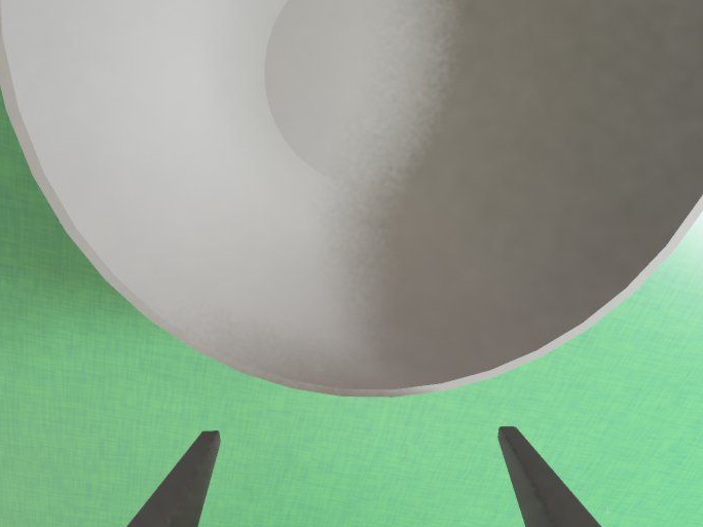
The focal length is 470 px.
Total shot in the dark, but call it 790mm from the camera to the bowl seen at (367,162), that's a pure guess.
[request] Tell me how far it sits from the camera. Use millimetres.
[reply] 175
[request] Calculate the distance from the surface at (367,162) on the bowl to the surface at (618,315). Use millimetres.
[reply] 132
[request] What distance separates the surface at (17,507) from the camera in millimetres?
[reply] 243
